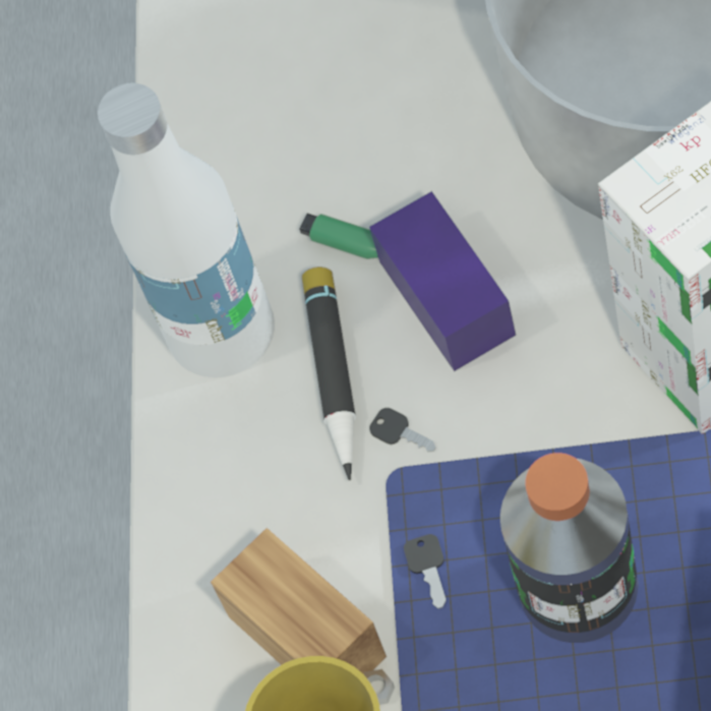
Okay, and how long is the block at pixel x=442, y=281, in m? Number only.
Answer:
0.09
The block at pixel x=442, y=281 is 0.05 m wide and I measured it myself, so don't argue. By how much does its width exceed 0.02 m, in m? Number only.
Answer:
0.03
